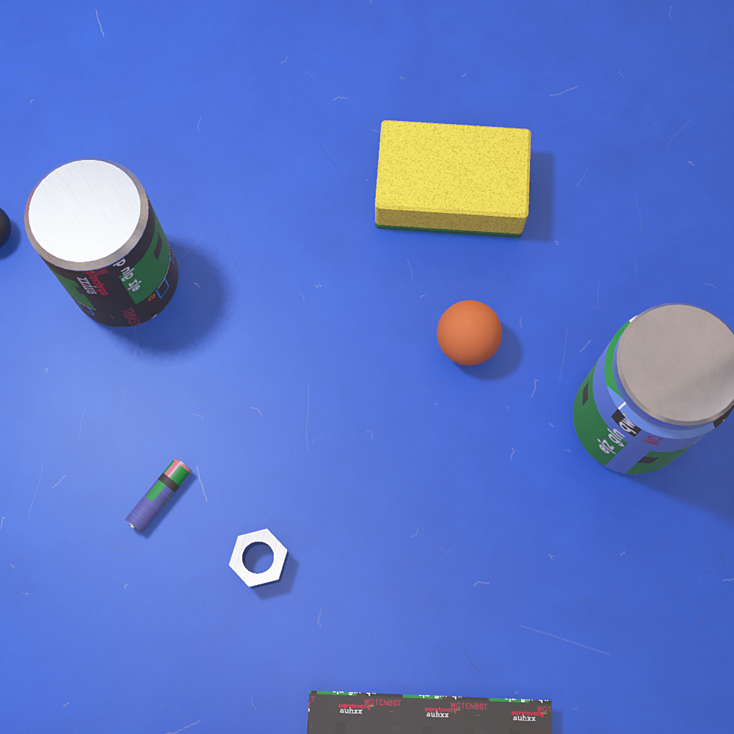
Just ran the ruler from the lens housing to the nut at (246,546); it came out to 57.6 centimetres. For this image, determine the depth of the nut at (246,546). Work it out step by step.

Depth ≈ 57.6 cm, as given
No estimate is needed, so the answer is 57.6 cm.
